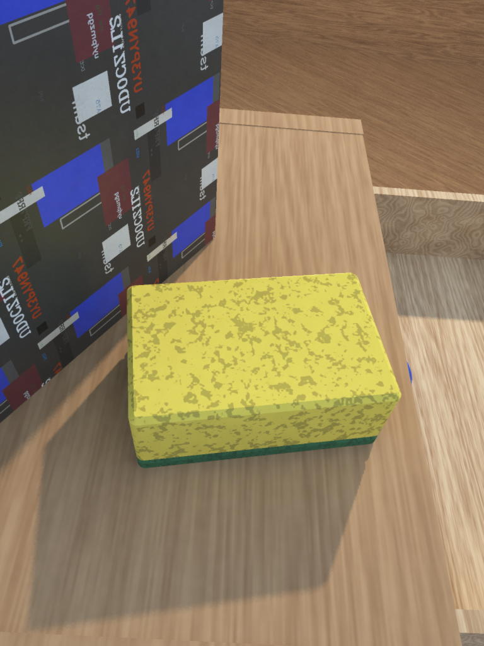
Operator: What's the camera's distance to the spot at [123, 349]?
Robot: 23.1 cm
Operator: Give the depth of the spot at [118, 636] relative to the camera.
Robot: 16.4 cm
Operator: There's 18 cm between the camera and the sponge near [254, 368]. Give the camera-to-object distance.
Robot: 18 cm
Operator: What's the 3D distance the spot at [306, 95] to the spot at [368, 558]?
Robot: 322.3 cm
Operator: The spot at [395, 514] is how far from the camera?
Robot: 18.9 cm
